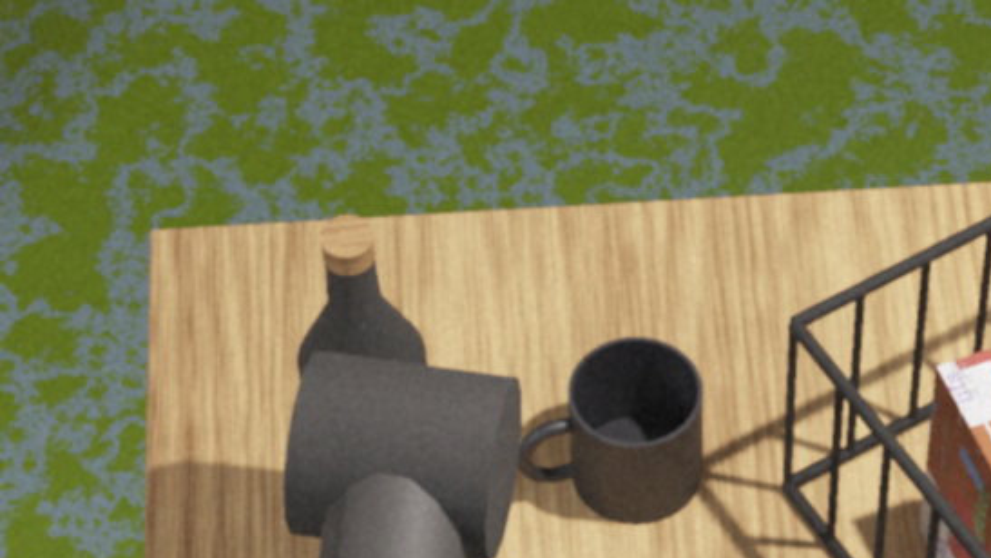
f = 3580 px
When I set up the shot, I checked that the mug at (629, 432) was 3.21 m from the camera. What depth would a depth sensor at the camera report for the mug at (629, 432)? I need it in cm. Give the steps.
Distance from the camera = 321.0 cm (as stated)
So the depth is 321.0 cm.
